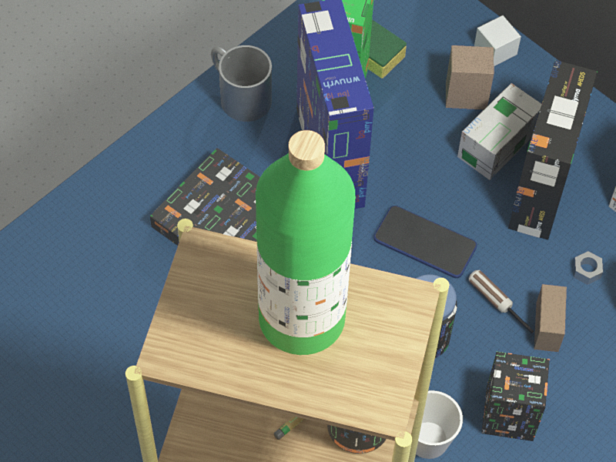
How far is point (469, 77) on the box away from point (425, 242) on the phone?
Straight line: 0.26 metres.
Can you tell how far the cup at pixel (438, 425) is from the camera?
2.09 metres, roughly.
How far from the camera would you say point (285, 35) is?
It's 2.43 metres away.
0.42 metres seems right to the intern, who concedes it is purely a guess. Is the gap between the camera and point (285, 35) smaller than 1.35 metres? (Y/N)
N
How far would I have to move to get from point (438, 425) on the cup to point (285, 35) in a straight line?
roughly 0.7 metres
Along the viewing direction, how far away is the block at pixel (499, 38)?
Maybe 2.38 metres.
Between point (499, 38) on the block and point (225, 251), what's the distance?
Around 0.93 metres, point to point.
